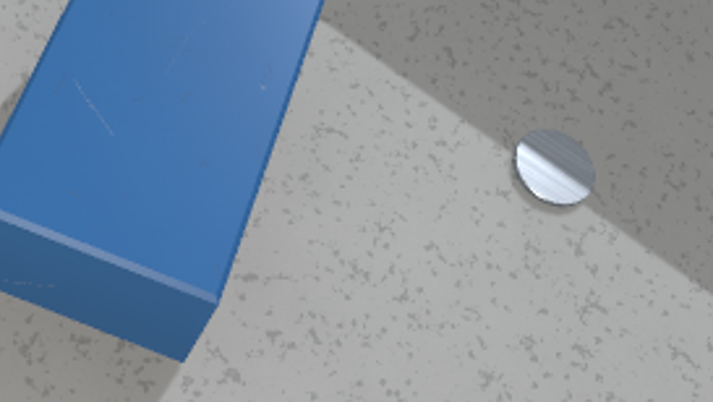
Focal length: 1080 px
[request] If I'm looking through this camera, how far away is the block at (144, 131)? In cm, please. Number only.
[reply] 20.3
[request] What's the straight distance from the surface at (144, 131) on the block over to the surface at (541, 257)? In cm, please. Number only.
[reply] 10.8
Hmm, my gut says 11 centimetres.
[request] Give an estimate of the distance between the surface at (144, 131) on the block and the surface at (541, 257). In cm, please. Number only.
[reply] 10.8
